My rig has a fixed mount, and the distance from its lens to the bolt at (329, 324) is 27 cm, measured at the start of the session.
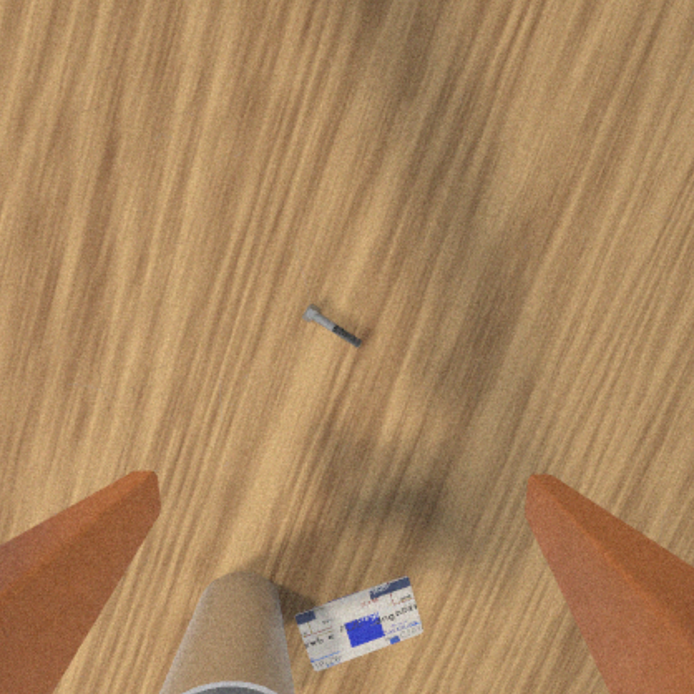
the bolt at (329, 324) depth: 27 cm
